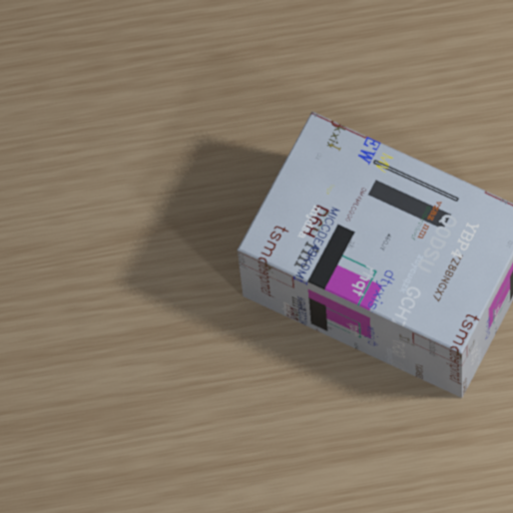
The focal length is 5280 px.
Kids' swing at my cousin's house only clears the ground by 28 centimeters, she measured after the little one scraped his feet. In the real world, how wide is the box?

13 centimeters

